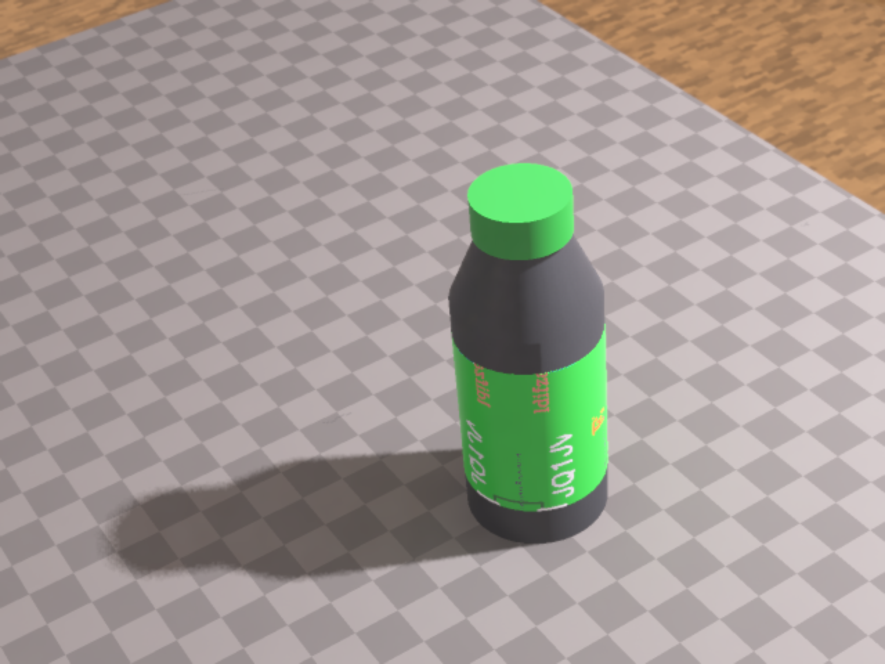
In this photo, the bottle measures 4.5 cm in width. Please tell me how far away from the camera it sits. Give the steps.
Physical size = 4.5 cm (as stated)
Endpoints: (453, 356), (604, 350)
Size in pixels = sqrt((604 - 453)^2 + (356 - 350)^2) = 151 px
Focal length ≈ 1610 px
Depth = focal length * physical size / size in pixels = 1610 * 4.5 / 151 = 48.0 cm
